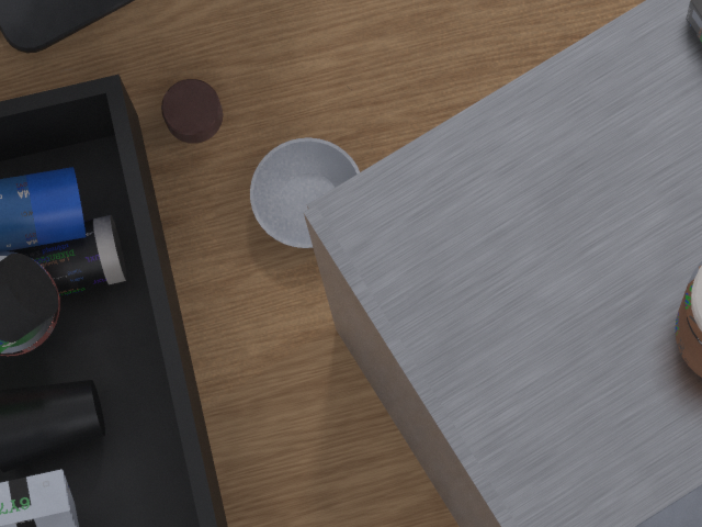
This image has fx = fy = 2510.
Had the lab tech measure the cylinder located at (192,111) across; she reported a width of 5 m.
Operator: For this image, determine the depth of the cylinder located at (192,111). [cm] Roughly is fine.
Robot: 218 cm, roughly.
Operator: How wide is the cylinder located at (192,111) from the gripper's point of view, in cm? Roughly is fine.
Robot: About 5 cm, going by the photo. Is 5 m a typo?
